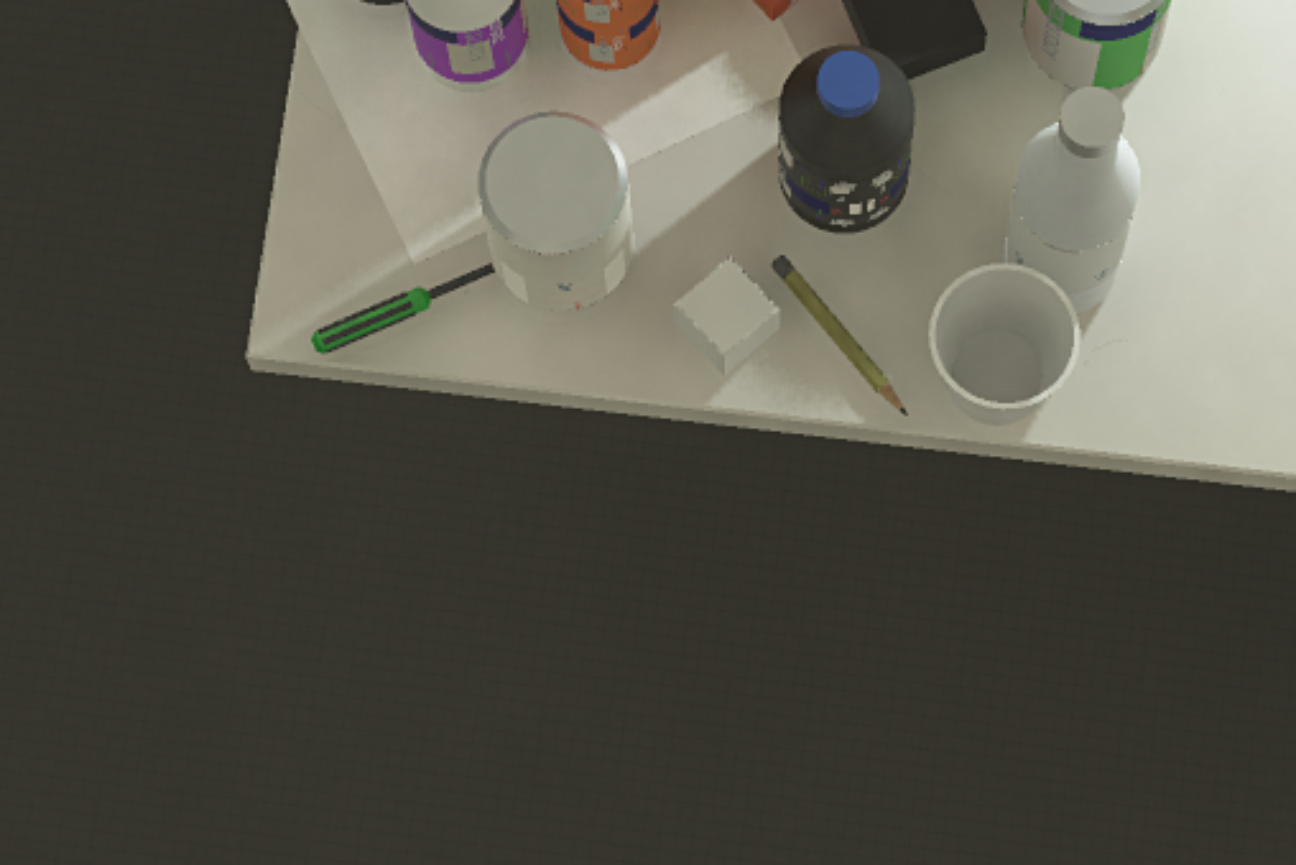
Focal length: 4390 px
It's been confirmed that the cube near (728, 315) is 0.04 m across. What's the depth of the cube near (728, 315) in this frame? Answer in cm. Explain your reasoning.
Actual size = 4.0 cm (from the question)
Endpoints: (694, 344), (759, 287)
Size in pixels = √((759 - 694)² + (344 - 287)²) = 86 px
Distance from the camera = focal length · actual size / size in pixels = 4390 · 4.0 / 86 = 204.2 cm
